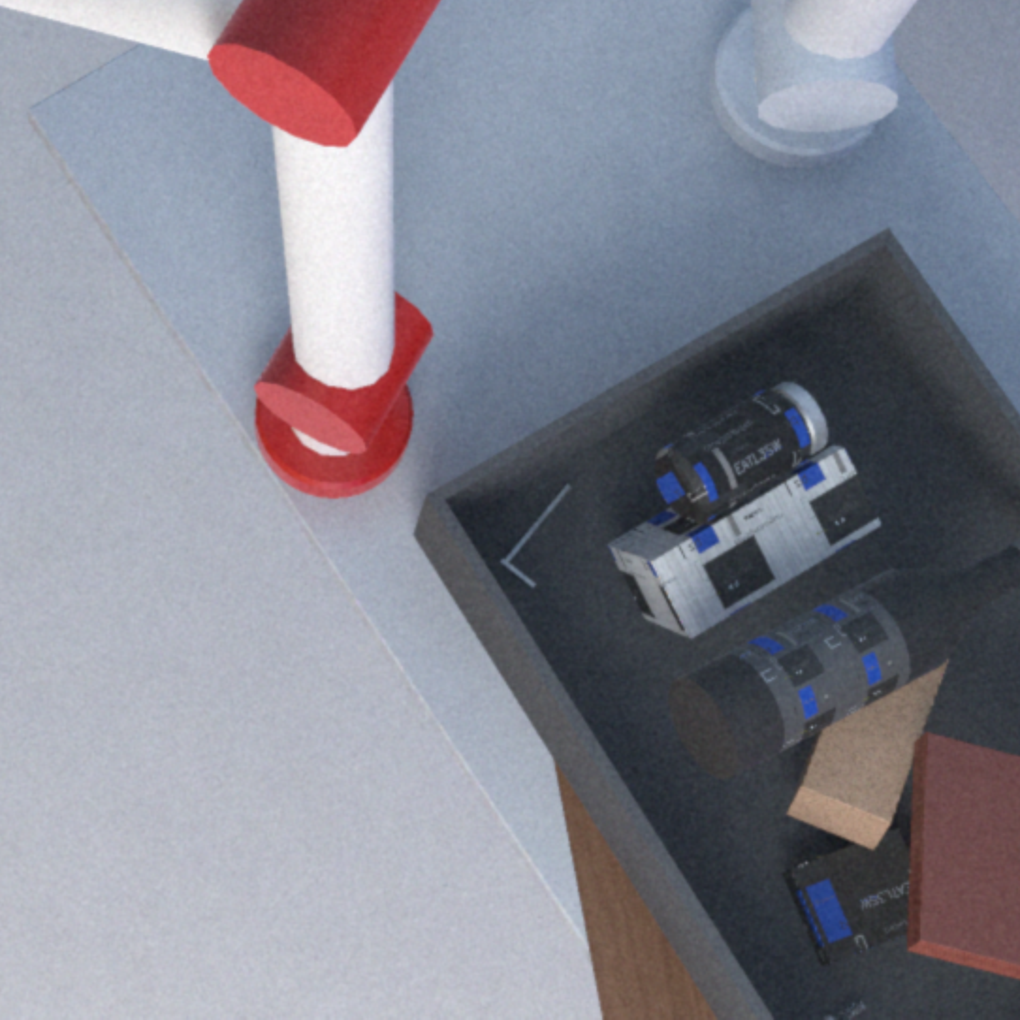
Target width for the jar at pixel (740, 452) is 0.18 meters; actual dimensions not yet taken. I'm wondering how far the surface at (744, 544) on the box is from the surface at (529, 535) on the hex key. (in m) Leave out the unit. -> 0.17
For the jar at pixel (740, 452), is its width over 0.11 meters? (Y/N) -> N.
